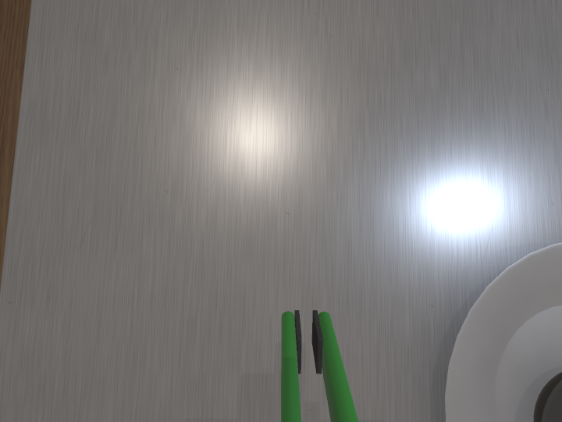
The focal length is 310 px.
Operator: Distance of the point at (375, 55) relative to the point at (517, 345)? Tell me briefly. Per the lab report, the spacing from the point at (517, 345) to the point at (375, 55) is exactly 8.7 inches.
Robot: The distance from the point at (517, 345) to the point at (375, 55) is 8.7 inches.
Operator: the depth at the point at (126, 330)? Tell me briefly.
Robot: The depth of the point at (126, 330) is 7.7 inches.
